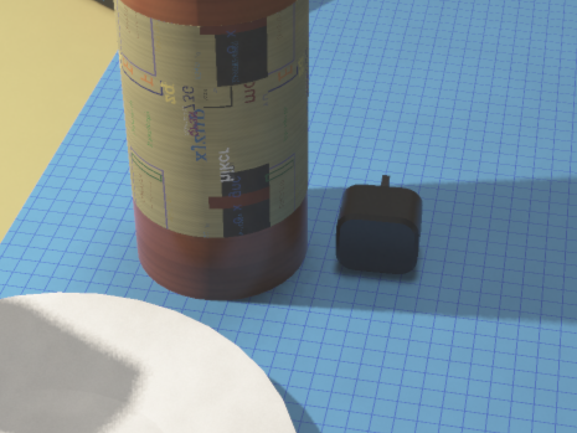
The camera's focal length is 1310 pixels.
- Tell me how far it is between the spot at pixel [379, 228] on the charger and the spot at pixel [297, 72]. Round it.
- About 10cm
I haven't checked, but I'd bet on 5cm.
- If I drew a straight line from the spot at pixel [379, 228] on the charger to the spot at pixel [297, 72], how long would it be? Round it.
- About 10cm
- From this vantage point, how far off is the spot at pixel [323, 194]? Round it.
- About 71cm
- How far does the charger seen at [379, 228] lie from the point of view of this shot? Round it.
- About 64cm
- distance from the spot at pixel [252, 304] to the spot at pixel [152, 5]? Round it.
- About 17cm
